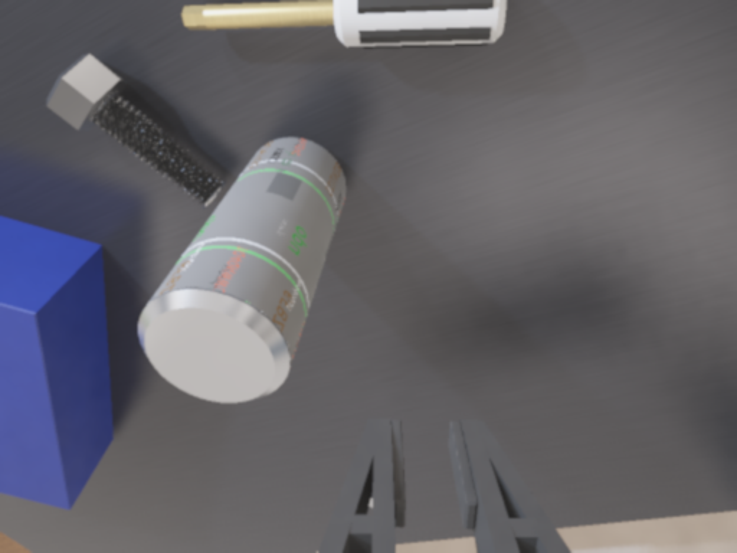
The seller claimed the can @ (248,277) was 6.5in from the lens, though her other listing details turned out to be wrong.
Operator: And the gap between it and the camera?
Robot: Approximately 6.7in.
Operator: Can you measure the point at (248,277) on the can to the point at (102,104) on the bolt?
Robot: Approximately 5.4in.
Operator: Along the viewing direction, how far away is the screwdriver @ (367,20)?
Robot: Approximately 8in.
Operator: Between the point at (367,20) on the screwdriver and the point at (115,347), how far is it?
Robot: Approximately 11.8in.
